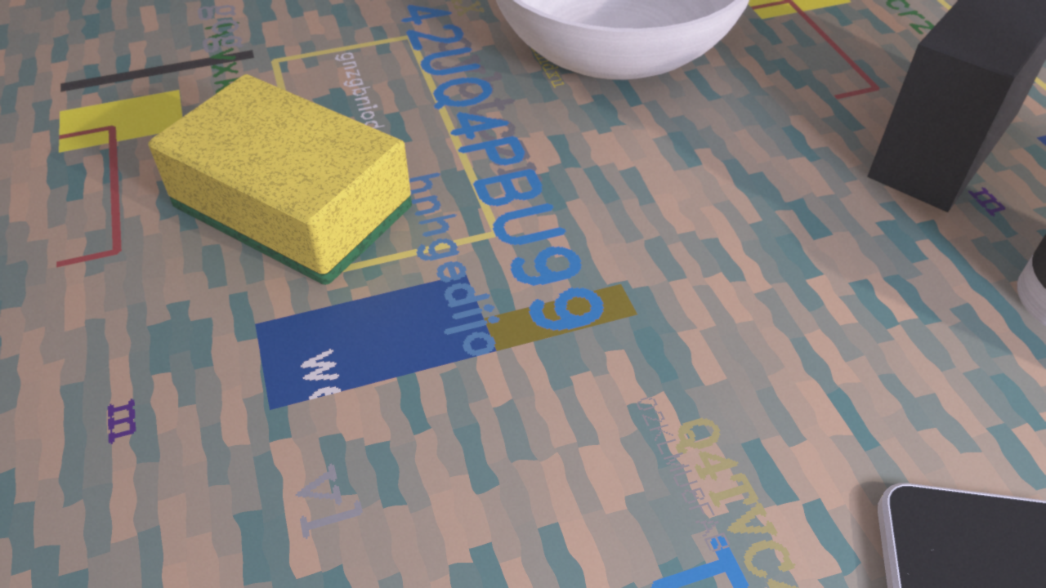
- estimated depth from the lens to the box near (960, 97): 374 mm
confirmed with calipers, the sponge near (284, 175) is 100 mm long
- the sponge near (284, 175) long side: 100 mm
